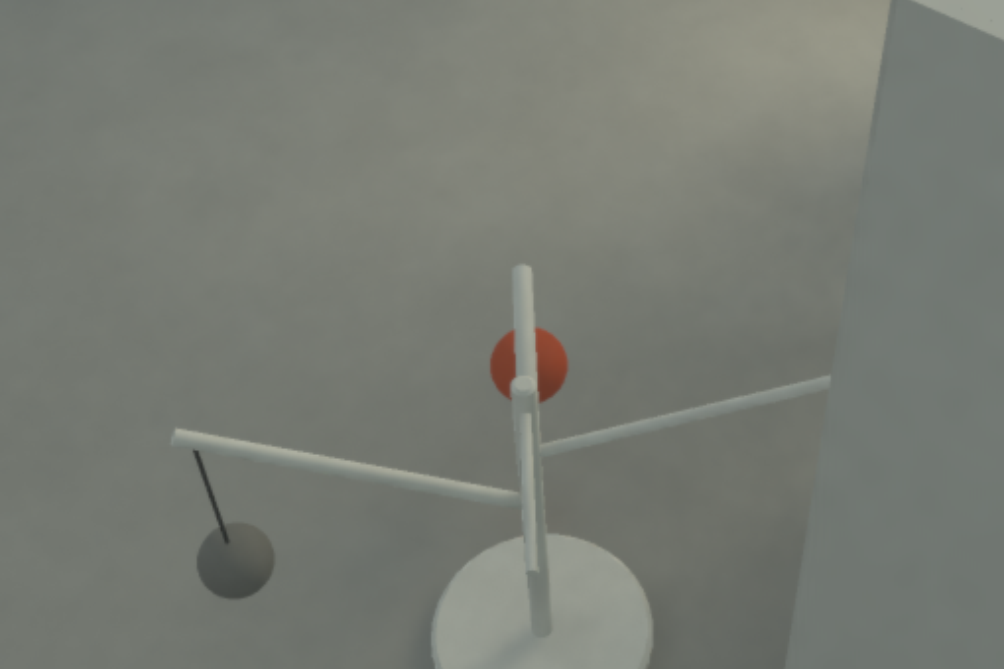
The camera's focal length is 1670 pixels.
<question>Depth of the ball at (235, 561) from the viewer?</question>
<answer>Looks like 0.863 metres.</answer>
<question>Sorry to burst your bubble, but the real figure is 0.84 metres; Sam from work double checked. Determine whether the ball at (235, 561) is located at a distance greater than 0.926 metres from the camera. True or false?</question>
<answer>false</answer>
